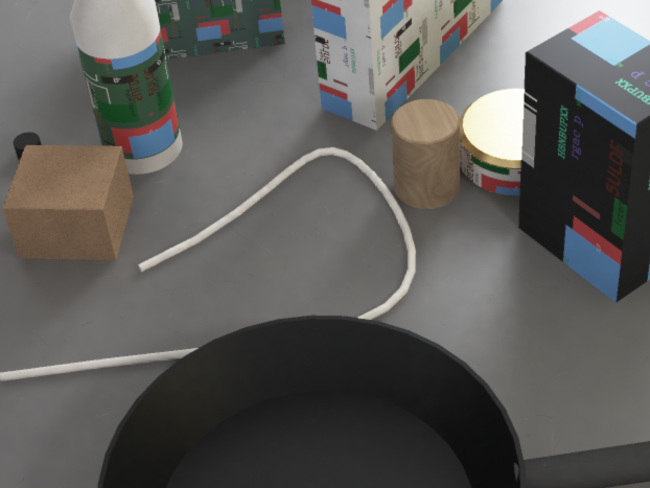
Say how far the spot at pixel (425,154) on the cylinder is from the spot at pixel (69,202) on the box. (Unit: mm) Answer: 244
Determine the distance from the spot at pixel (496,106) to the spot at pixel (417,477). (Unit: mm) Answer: 307
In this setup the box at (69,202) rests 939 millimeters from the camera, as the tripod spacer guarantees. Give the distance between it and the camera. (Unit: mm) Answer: 939
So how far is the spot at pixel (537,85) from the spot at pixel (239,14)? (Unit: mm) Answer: 324
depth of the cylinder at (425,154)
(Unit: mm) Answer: 943
